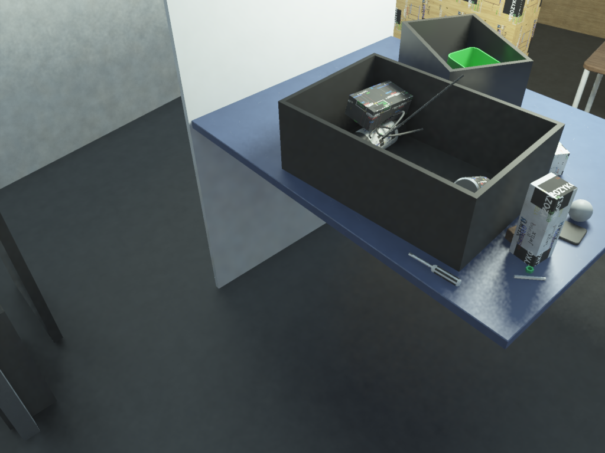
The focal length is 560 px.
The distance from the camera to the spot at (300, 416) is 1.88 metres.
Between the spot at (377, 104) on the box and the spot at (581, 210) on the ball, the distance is 0.58 metres.
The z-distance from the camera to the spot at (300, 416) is 1.88 metres.
